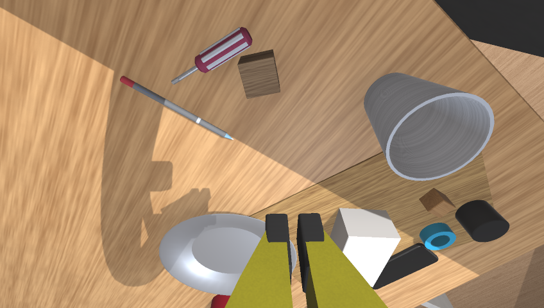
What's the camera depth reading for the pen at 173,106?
Somewhere near 30.2 cm.
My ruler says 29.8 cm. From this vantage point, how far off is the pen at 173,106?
29.8 cm.
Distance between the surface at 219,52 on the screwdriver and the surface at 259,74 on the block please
It comes to 4.7 cm.
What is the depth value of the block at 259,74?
The camera is 24.9 cm from the block at 259,74.
